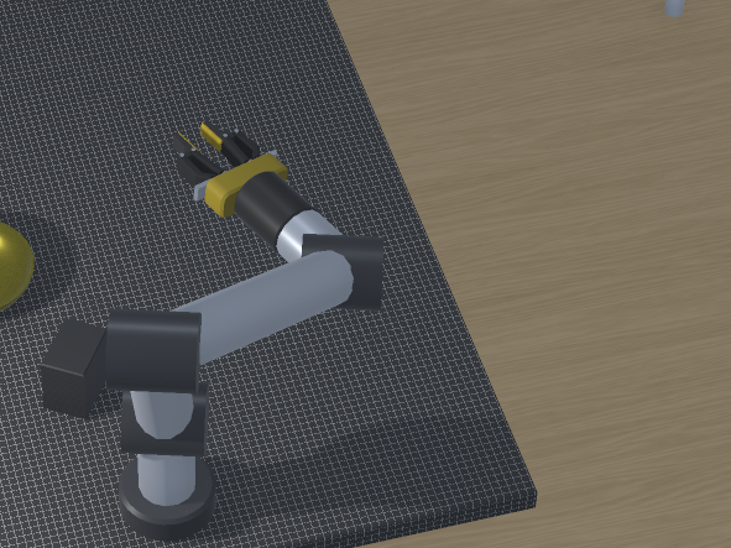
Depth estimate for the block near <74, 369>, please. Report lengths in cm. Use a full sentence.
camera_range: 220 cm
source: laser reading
The block near <74, 369> has a depth from the camera of 220 cm.
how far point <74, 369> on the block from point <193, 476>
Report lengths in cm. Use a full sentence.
In the real scene, point <74, 369> on the block and point <193, 476> are separated by 14 cm, point to point.
